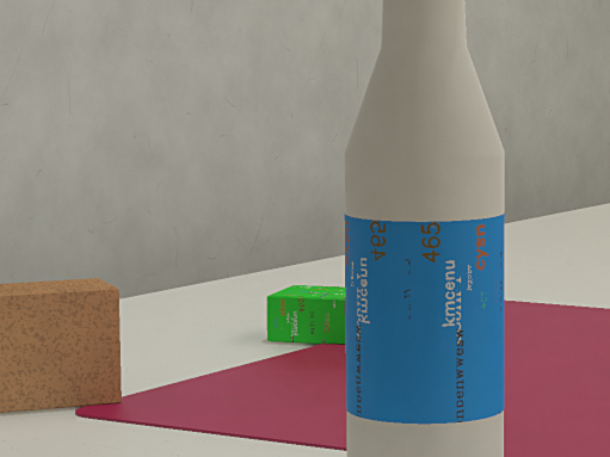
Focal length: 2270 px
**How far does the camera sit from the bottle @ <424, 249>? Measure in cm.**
82.6 cm

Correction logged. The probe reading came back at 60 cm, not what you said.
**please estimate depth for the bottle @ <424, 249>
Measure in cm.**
60 cm

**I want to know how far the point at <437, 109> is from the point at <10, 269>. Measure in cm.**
49.2 cm

